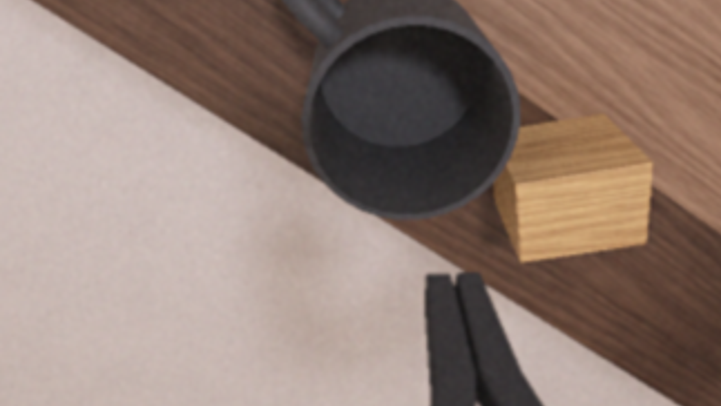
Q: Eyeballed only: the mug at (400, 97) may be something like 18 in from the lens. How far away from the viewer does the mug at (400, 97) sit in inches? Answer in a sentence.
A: Its depth is about 11.9 in.
